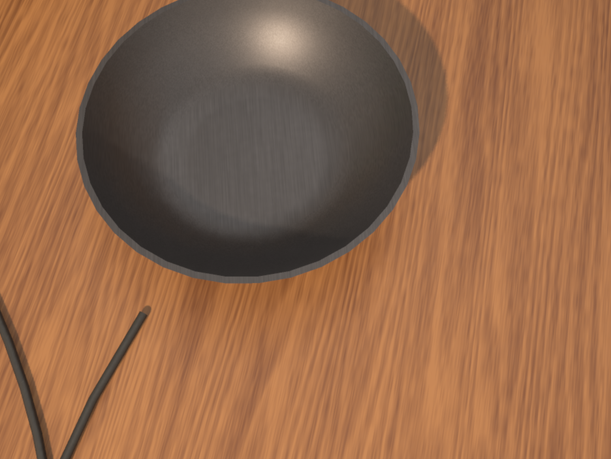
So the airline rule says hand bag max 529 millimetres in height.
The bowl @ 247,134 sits 359 millimetres from the camera.
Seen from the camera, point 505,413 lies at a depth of 308 millimetres.
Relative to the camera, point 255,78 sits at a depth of 370 millimetres.
